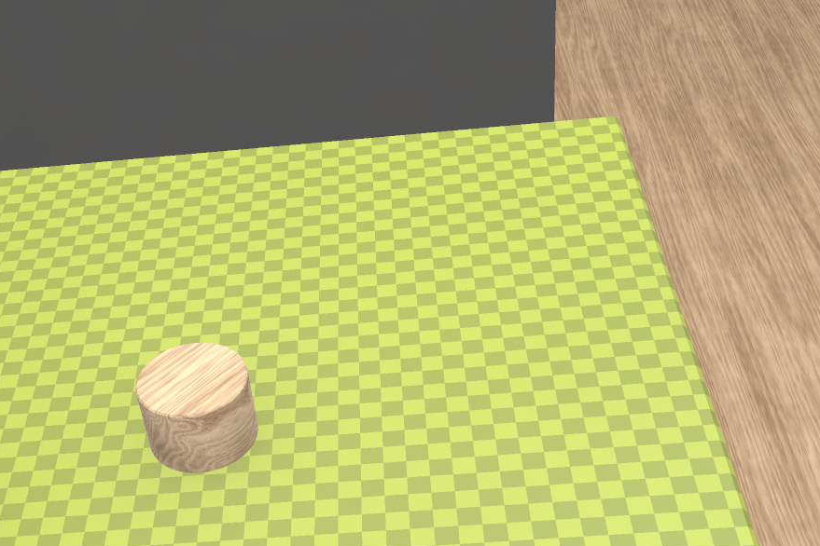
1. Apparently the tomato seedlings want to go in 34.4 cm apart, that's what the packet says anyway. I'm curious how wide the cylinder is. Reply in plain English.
About 4 cm across.
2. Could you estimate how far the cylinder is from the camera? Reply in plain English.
Around 45.1 cm.
